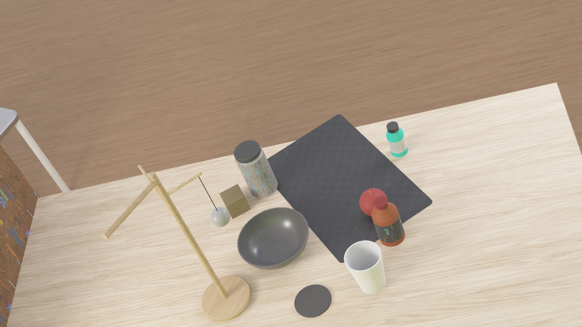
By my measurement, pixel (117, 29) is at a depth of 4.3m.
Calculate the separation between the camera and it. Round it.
4.3m.
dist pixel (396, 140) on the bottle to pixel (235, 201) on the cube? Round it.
Approximately 0.4m.
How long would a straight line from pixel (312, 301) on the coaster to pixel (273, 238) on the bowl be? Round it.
Approximately 0.2m.
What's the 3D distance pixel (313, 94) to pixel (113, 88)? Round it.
Approximately 1m.
